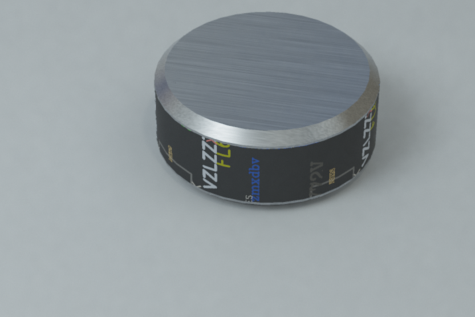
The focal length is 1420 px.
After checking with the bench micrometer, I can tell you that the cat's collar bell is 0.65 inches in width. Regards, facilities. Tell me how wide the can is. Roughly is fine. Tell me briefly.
It measures about 3 inches.
